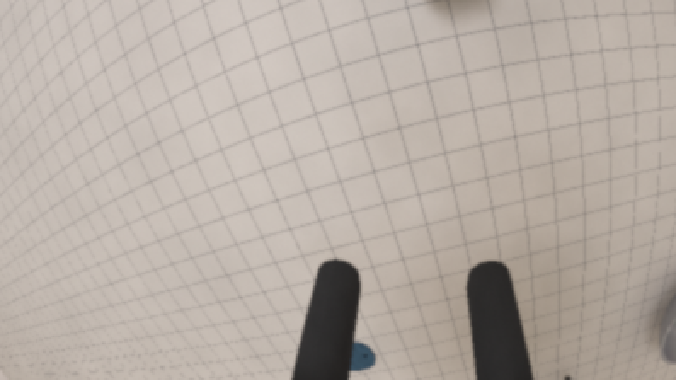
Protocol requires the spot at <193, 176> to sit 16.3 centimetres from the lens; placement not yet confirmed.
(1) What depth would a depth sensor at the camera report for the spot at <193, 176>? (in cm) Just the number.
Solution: 19.1
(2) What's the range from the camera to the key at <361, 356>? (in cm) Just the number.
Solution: 22.5
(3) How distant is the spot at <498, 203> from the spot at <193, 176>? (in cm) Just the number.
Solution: 16.2
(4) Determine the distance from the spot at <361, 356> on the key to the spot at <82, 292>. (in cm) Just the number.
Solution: 23.2
